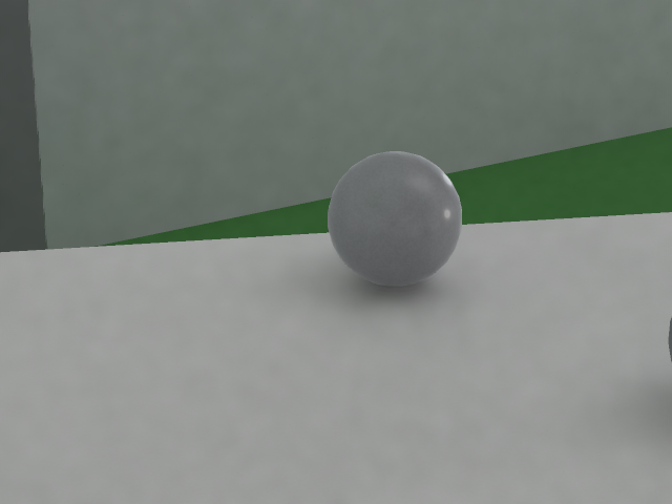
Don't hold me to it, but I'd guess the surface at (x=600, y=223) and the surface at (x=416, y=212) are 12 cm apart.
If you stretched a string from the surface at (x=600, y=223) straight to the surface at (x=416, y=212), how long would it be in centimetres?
Around 10.1 centimeters
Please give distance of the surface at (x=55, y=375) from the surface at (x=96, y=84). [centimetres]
Around 366.8 centimeters
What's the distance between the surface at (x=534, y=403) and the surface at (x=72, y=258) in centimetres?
Around 17.2 centimeters
